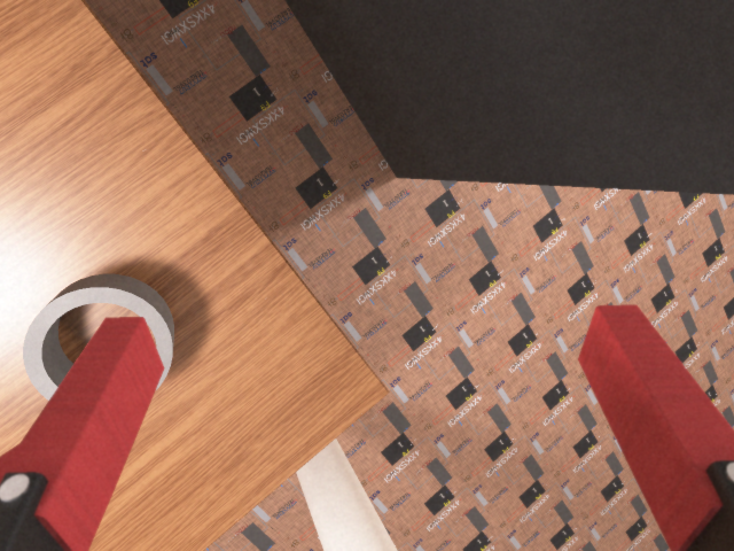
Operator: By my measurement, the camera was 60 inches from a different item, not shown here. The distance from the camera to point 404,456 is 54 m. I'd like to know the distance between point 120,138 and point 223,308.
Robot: about 6 inches
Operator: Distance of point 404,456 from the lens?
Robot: I think there's been a mix-up: it looks like 54 inches, not 54 m.
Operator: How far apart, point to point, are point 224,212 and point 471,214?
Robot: about 38 inches
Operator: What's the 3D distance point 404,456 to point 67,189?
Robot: about 47 inches
